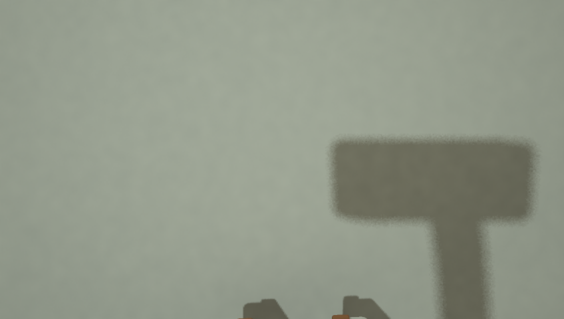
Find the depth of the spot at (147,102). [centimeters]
12 cm

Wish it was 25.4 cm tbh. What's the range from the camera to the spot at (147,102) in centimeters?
12 cm

